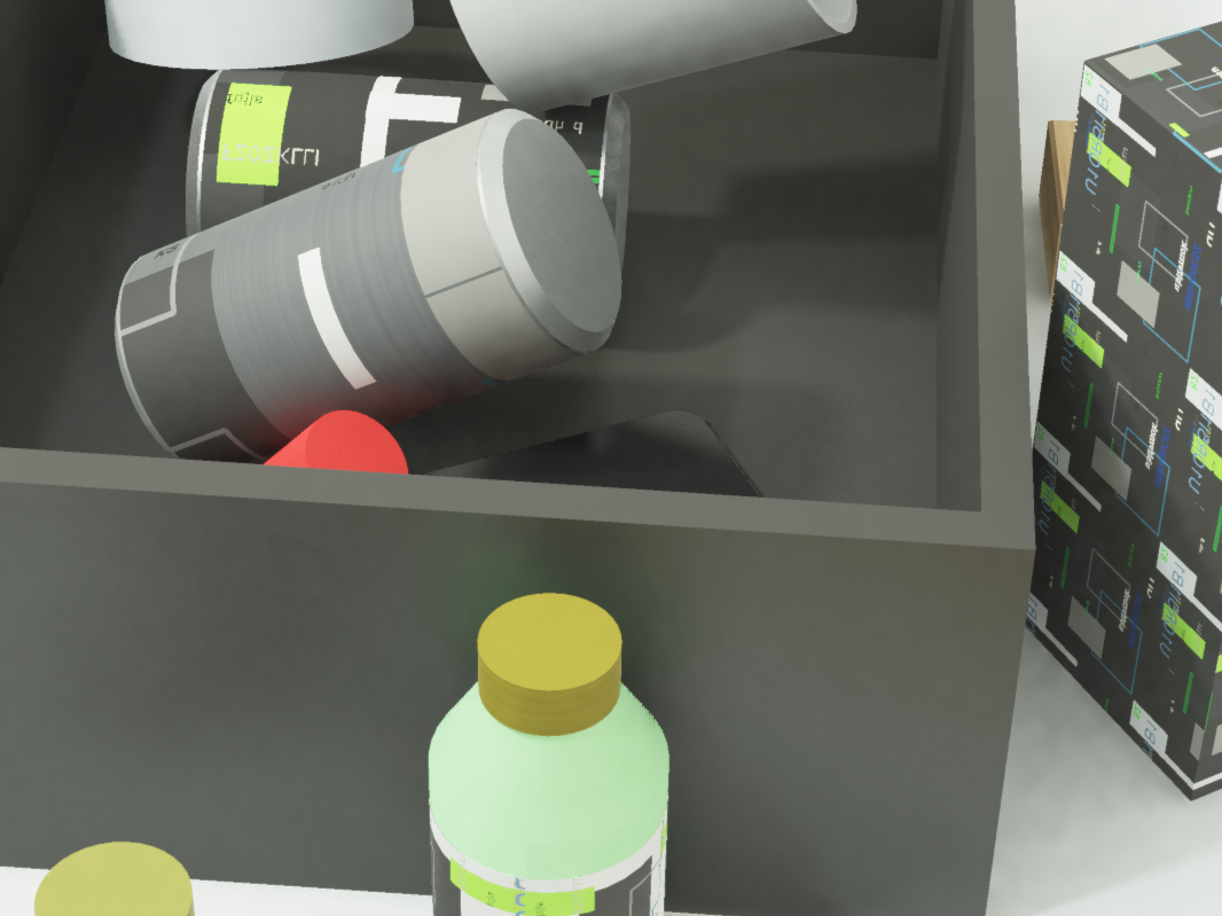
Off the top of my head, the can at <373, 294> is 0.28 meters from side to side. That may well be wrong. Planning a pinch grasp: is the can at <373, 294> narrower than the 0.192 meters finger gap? yes
